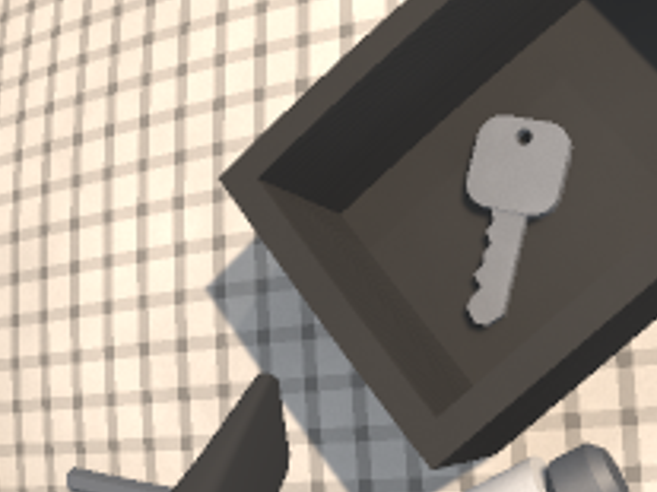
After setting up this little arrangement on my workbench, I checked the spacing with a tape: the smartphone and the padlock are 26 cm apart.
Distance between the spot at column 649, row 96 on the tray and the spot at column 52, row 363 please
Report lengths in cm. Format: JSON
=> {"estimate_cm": 18.1}
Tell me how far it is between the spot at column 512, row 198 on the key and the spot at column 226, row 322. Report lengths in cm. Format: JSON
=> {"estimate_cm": 8.2}
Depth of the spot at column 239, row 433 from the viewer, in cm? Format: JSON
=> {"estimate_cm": 9.4}
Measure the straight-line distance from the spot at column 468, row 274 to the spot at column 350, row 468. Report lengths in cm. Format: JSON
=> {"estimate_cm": 5.5}
